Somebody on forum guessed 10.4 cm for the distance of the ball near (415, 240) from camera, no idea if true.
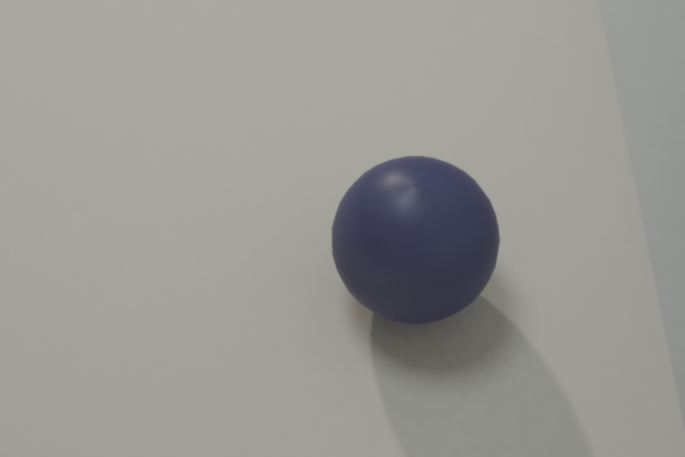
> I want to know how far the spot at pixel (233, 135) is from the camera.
The camera sees the spot at pixel (233, 135) at a depth of 37.4 cm.
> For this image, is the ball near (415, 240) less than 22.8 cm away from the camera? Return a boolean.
false
